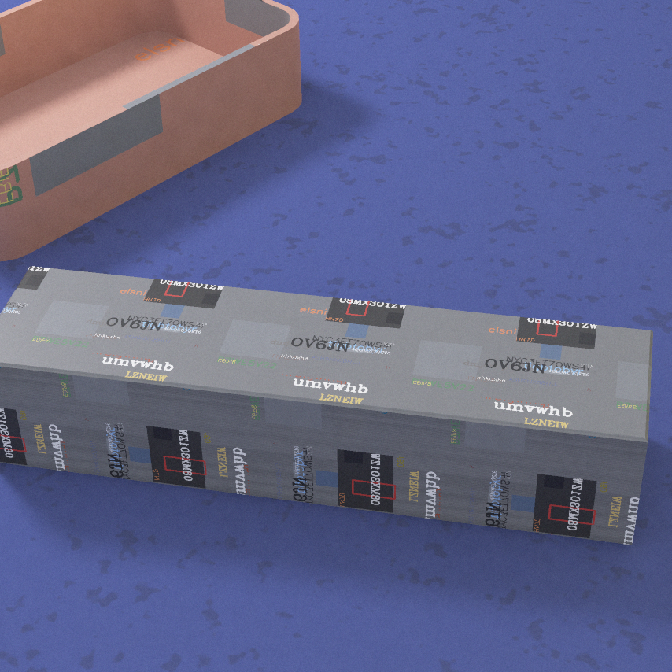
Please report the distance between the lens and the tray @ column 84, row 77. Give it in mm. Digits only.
577

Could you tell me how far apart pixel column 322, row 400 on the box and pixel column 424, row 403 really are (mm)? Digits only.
26

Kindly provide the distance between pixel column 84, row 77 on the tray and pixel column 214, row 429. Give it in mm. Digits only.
245

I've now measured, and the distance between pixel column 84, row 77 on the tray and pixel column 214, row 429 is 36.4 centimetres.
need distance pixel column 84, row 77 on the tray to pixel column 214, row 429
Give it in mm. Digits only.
364

